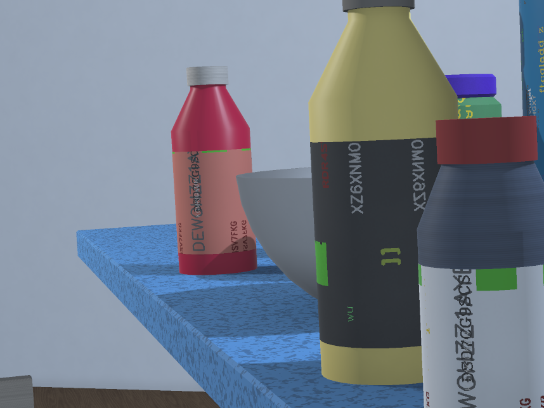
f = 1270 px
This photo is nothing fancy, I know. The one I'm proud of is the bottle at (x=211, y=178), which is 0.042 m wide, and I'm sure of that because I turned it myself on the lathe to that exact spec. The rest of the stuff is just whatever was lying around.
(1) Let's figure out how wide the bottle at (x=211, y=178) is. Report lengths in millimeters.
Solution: 42 mm
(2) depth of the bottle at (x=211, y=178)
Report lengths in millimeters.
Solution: about 672 mm
